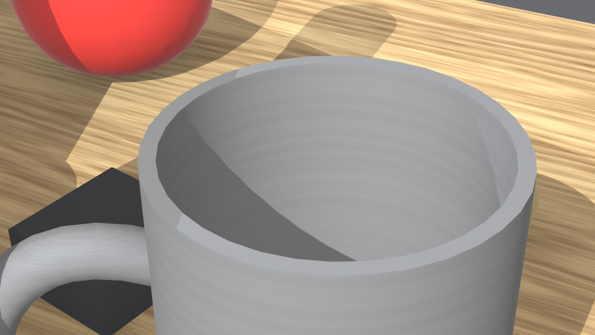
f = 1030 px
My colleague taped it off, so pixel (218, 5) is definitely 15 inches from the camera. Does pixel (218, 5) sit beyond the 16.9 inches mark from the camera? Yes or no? No.
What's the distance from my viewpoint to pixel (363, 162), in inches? Roughly 6.8 inches.
